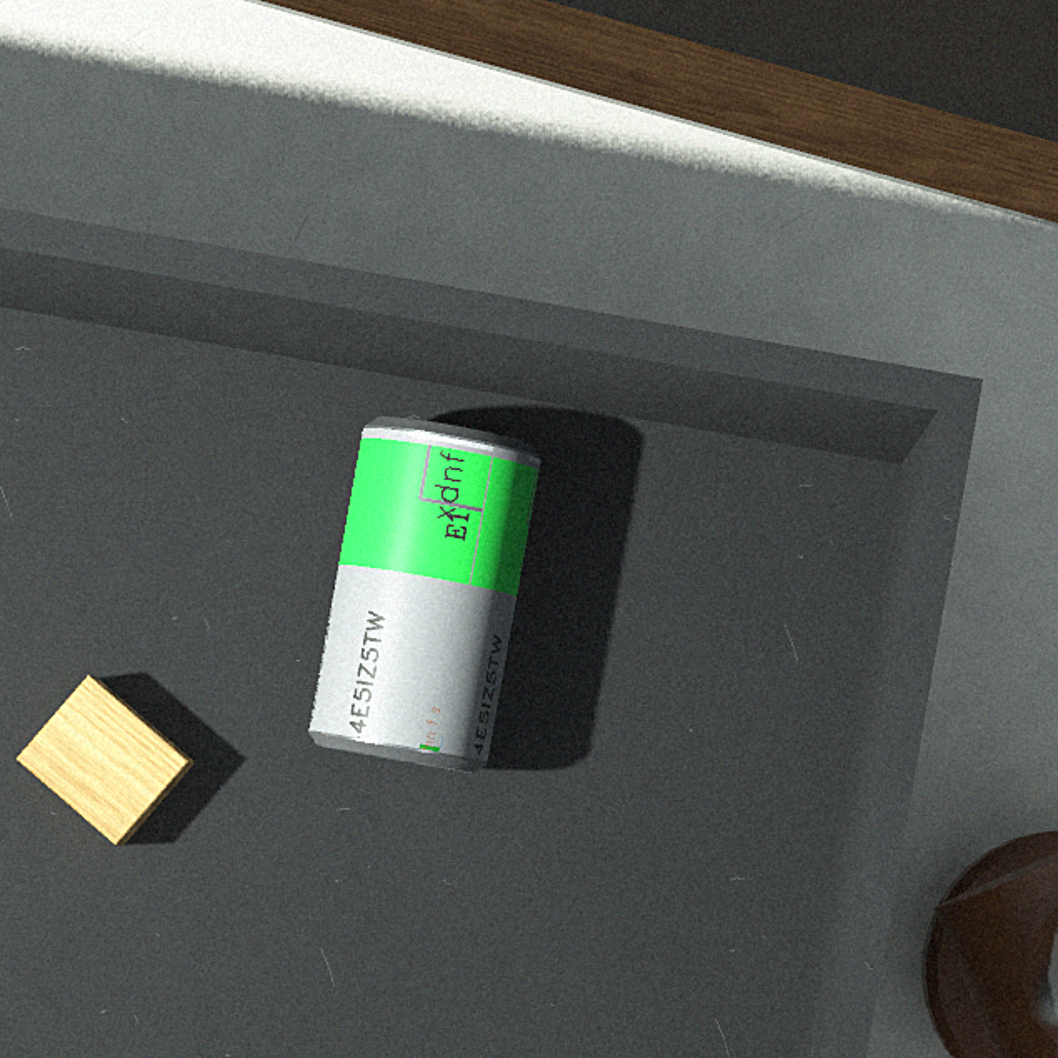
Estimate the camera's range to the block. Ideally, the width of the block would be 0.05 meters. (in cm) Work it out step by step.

Actual size ≈ 5.1 cm
Edge pixels: (53, 715), (158, 806)
Apparent size = √((158 - 53)² + (806 - 715)²) = 139 px
Focal length ≈ 4730 px
Depth = focal length · actual size / apparent size = 4730 · 5.1 / 139 = 173.5 cm
